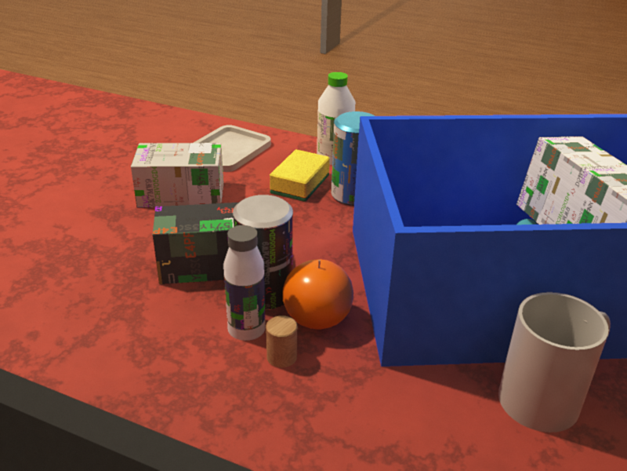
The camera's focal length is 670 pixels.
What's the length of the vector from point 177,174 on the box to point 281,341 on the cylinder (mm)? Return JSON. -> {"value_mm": 355}
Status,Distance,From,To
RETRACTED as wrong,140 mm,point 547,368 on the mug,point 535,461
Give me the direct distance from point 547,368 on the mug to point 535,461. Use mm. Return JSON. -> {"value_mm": 89}
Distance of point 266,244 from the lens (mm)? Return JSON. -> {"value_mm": 729}
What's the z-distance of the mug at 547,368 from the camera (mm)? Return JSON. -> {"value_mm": 605}
